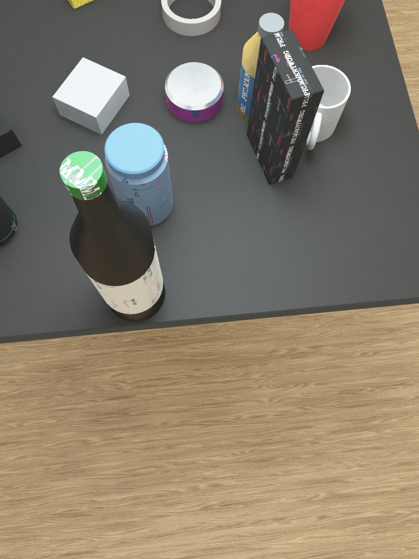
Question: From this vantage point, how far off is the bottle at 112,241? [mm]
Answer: 404 mm

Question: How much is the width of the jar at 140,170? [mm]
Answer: 70 mm

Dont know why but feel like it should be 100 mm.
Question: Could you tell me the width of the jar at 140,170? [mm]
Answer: 70 mm

